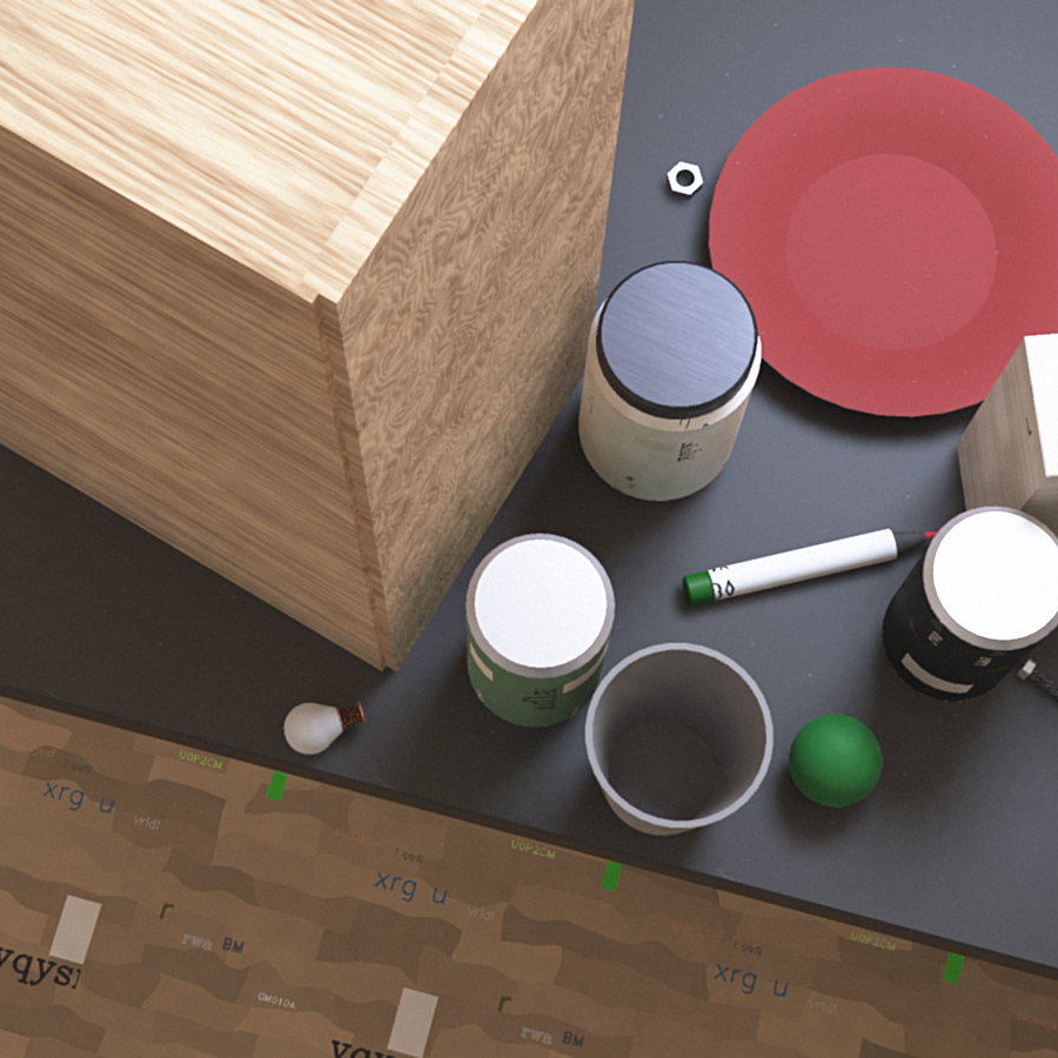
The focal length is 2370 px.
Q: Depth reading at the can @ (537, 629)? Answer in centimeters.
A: 104.4
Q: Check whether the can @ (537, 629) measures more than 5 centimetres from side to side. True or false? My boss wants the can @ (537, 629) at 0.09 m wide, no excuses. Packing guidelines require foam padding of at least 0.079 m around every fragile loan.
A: True.
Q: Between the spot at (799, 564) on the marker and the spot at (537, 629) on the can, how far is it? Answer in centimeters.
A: 17.9
